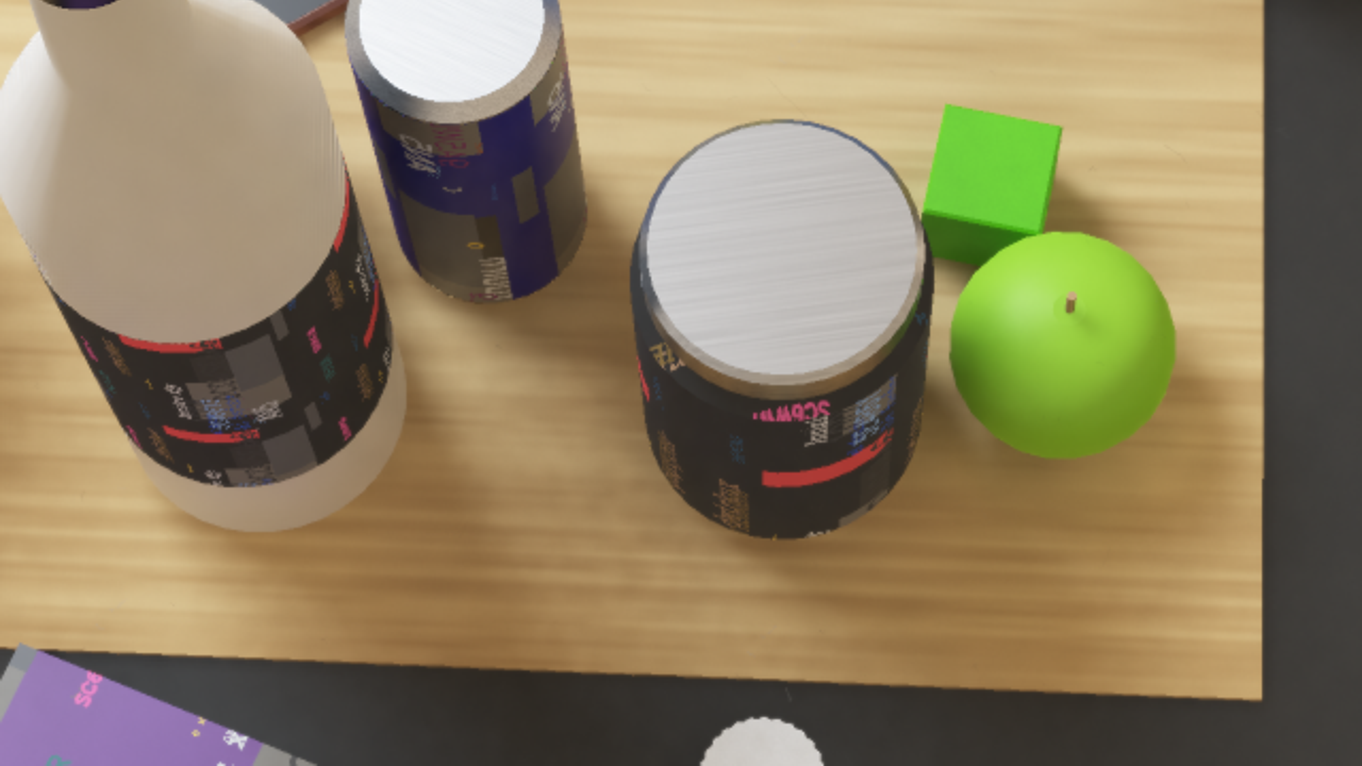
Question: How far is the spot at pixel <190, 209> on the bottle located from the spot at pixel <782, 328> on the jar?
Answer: 0.152m

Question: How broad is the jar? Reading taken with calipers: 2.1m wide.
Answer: I think there's been a mix-up: it looks like 0.072m, not 2.1m.

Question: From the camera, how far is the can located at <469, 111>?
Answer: 0.92m

